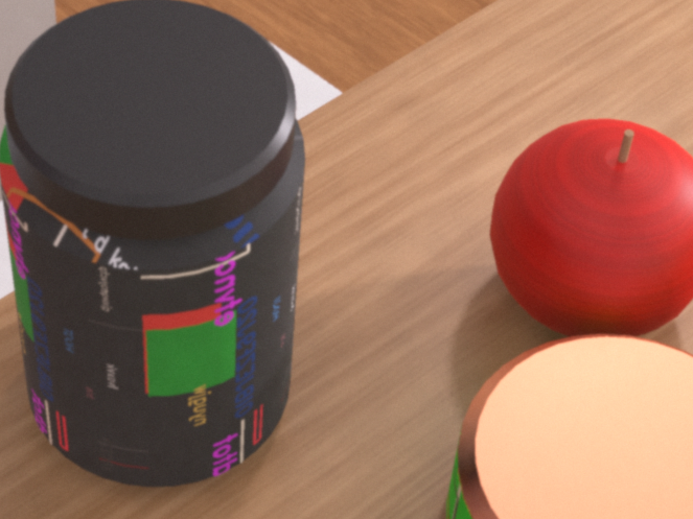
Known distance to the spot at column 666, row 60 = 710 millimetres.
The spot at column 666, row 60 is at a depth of 710 millimetres.
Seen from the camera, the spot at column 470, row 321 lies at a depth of 622 millimetres.
